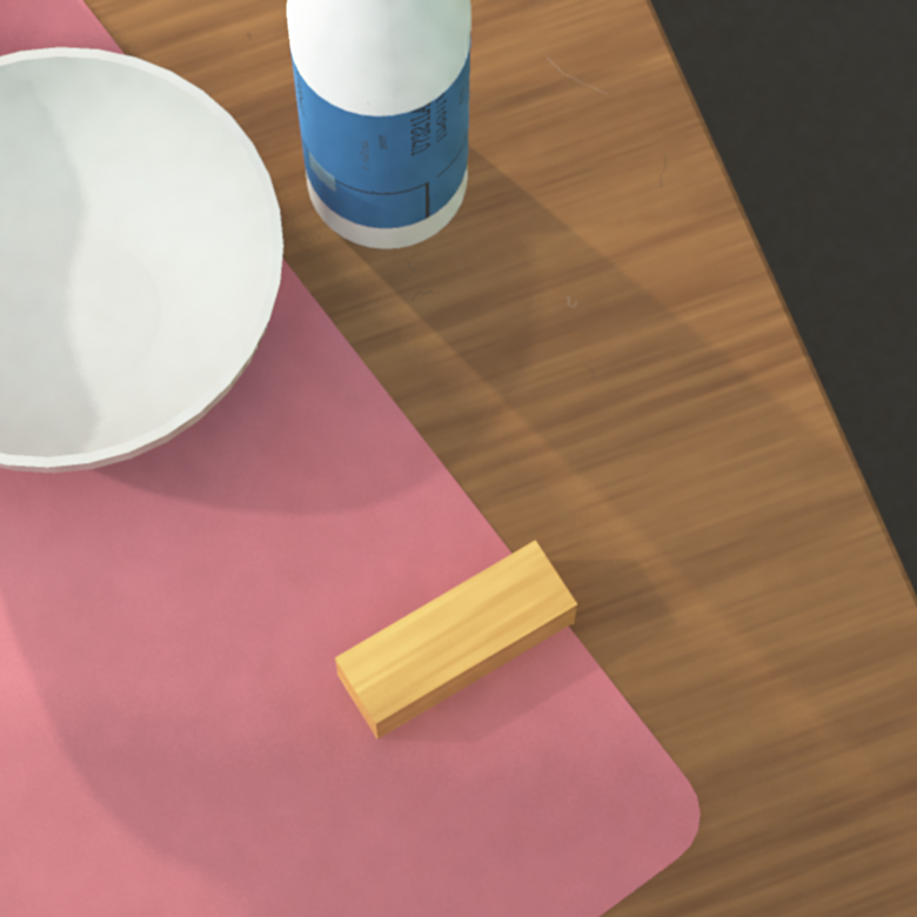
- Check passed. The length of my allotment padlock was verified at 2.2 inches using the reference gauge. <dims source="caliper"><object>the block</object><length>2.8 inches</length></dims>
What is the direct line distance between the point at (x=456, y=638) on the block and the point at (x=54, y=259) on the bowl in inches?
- Approximately 7.2 inches
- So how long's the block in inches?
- 2.8 inches
